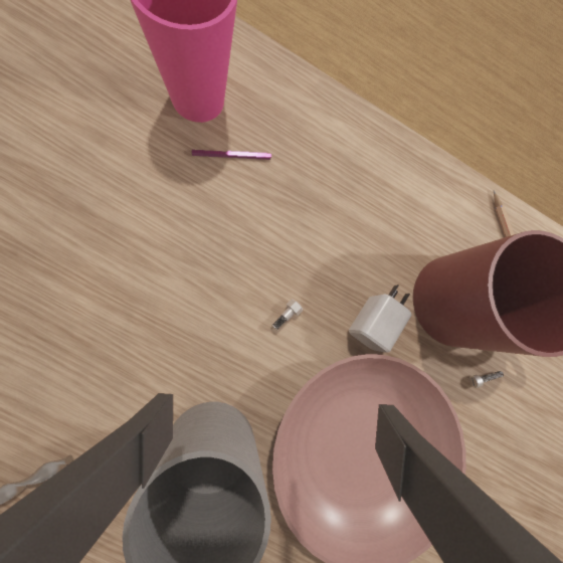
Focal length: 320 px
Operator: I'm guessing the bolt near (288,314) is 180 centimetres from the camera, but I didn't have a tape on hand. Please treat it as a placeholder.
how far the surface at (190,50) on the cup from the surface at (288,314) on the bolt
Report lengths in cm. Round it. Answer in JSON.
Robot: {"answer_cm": 20}
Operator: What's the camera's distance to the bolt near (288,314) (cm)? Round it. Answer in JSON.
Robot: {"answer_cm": 27}
